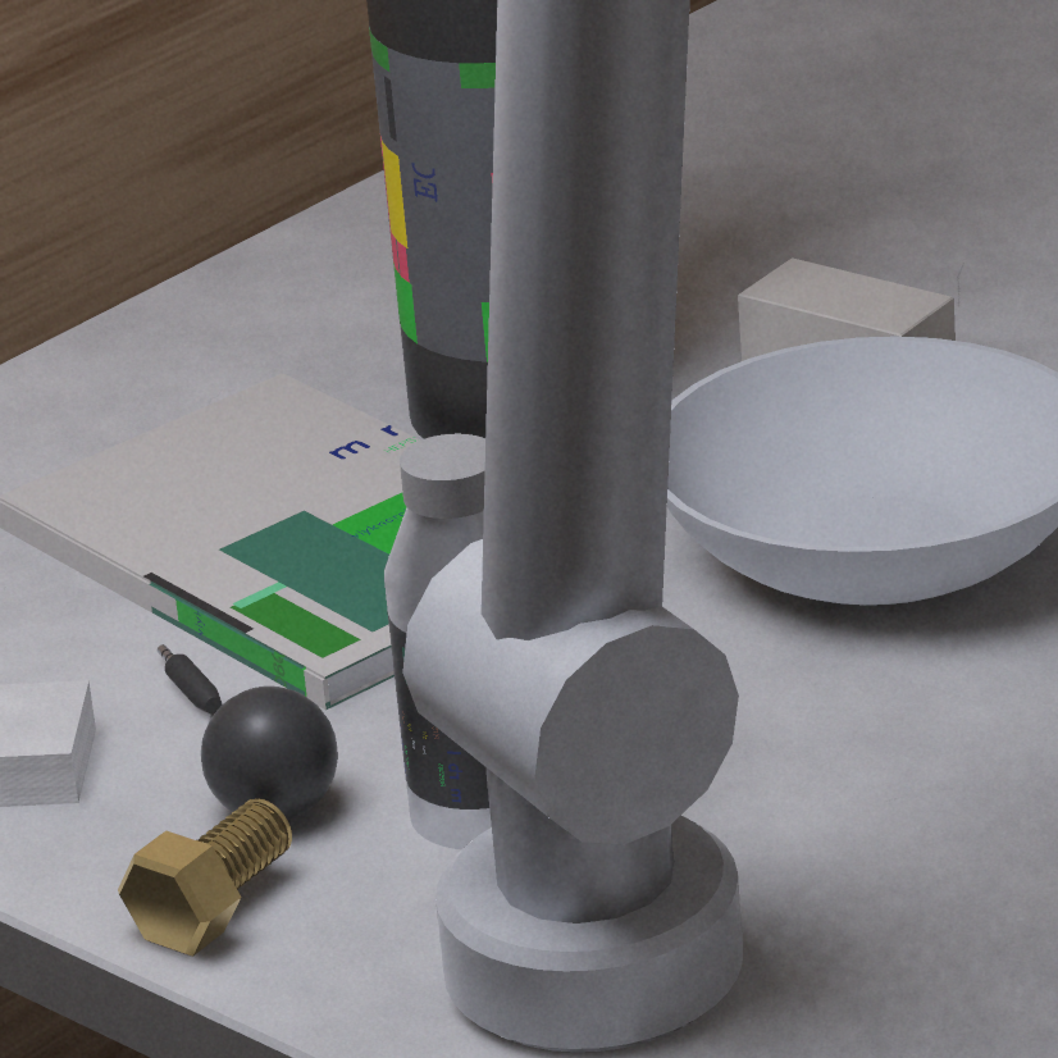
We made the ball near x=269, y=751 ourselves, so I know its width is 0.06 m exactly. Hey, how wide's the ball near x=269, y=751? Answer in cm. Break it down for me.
Real size = 6.0 cm (from the question)
Answer: 6.0 cm
